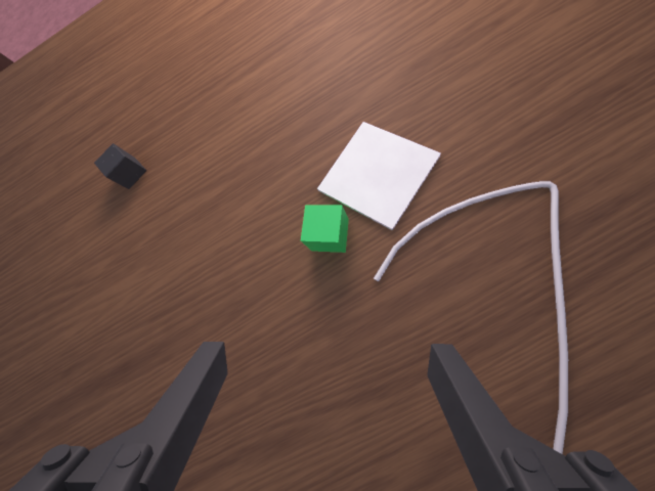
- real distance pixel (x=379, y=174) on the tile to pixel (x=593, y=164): 0.187m
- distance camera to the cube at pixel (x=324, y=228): 0.27m
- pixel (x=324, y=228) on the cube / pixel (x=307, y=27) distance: 0.305m
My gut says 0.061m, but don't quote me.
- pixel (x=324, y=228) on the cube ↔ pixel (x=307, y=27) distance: 0.305m
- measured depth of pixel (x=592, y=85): 0.283m
